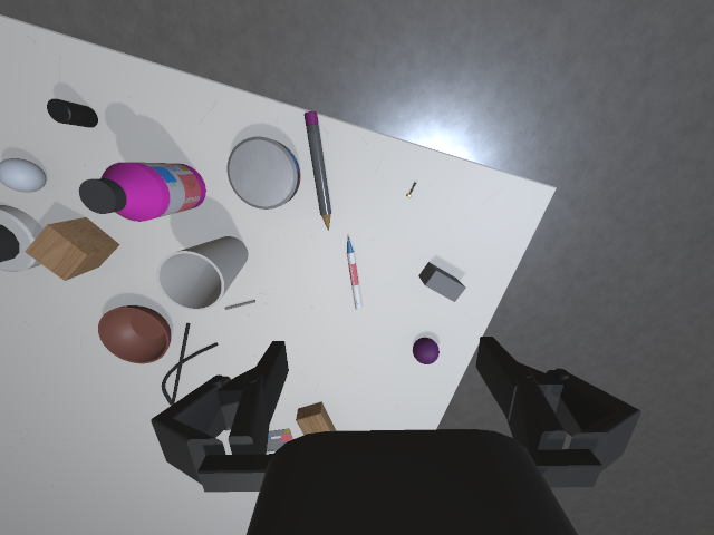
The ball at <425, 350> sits 17 in from the camera.
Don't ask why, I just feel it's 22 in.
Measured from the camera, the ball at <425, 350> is 17 in away.
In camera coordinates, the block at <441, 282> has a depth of 15 in.
